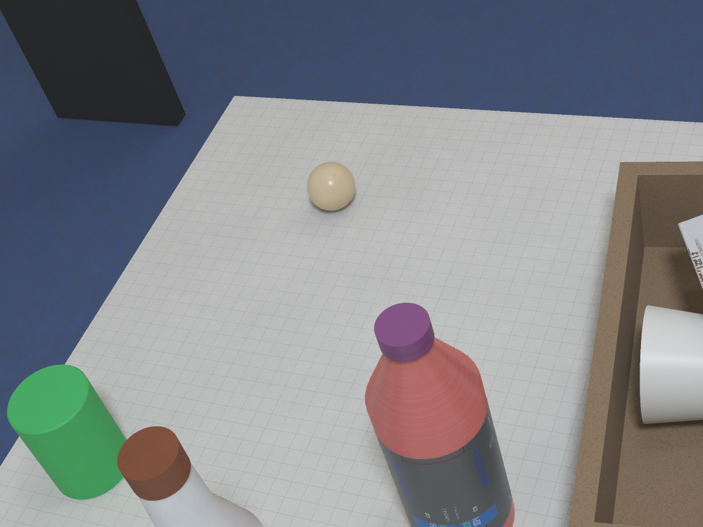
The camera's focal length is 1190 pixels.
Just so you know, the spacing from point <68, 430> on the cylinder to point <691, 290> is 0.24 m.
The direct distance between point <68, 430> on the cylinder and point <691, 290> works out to 0.24 m.
